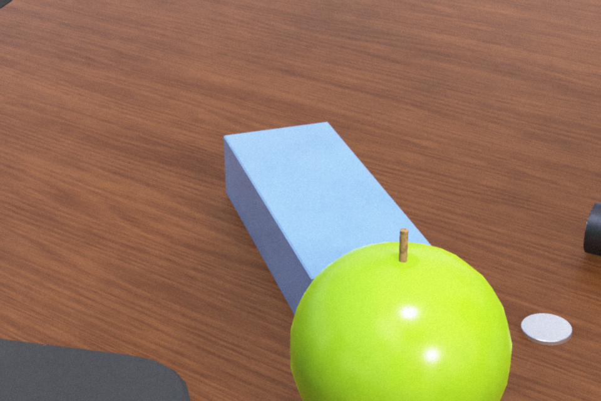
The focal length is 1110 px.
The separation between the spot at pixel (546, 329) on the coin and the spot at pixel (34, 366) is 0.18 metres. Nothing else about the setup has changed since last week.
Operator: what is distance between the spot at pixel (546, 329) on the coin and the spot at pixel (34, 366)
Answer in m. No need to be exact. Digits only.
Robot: 0.18
